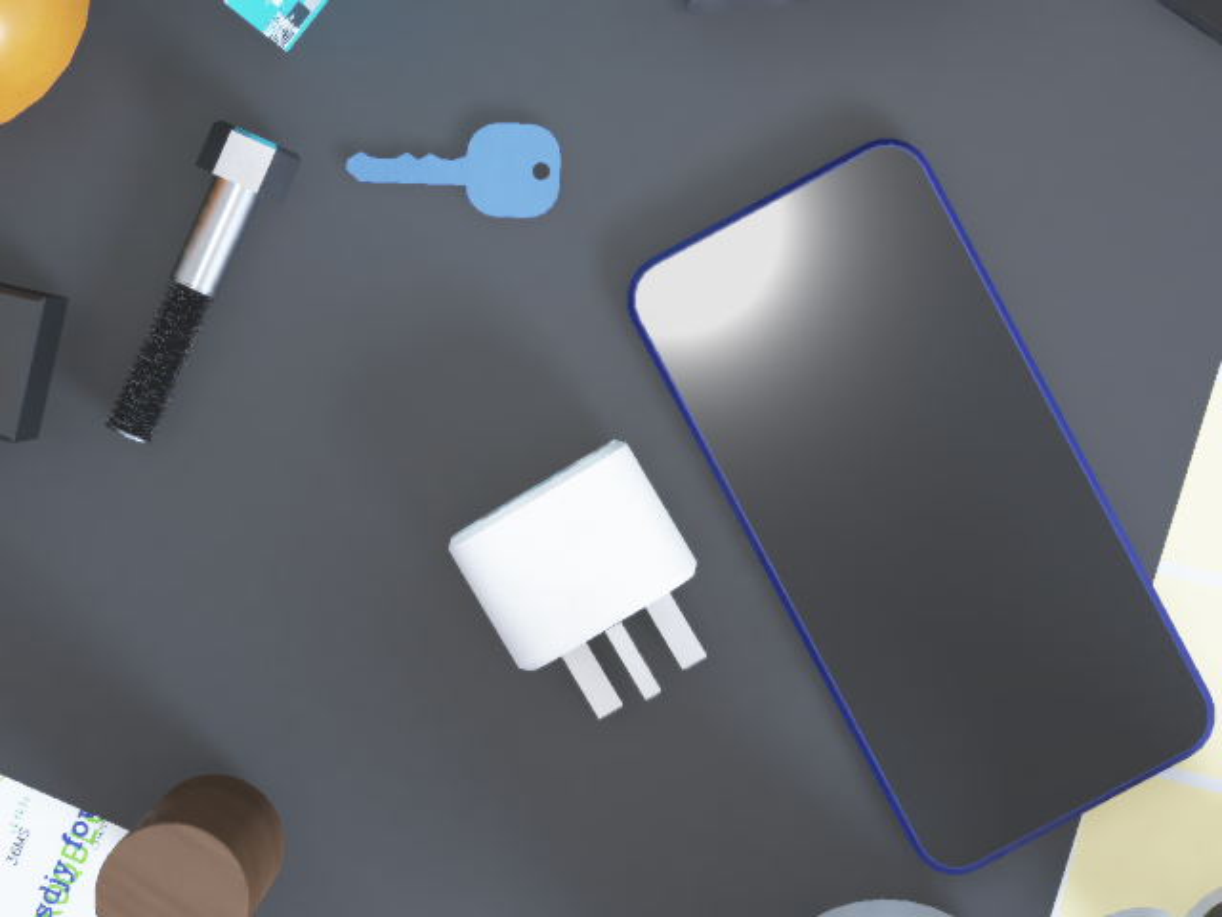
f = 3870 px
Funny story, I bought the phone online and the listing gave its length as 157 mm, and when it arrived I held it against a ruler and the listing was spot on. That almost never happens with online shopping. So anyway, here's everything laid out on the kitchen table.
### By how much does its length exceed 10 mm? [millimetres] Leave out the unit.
147

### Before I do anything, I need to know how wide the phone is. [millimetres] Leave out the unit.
75

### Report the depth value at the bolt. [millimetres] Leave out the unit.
870

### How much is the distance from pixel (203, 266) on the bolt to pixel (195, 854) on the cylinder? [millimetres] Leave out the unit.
142

